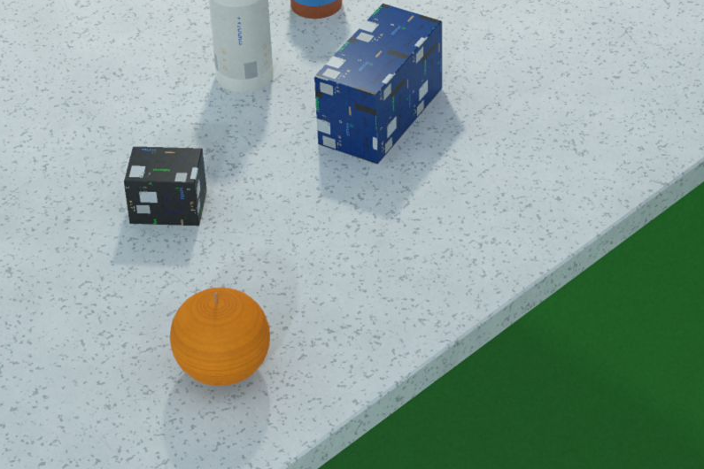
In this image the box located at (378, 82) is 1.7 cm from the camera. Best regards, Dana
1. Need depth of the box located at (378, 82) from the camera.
Roughly 1.7 m. The 1.7 cm figure must have the wrong number or unit.
